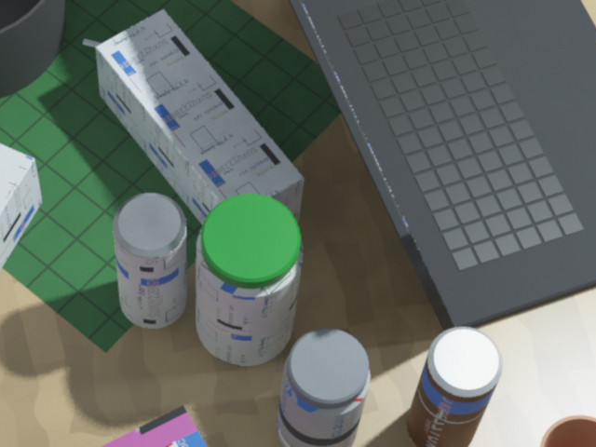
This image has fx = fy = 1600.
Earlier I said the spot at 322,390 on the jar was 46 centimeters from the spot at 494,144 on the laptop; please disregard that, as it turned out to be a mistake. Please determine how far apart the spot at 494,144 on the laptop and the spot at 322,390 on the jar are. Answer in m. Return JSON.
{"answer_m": 0.333}

